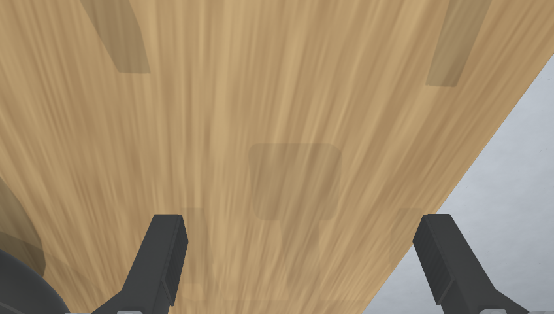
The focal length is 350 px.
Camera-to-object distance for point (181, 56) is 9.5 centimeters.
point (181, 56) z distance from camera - 9.5 centimeters
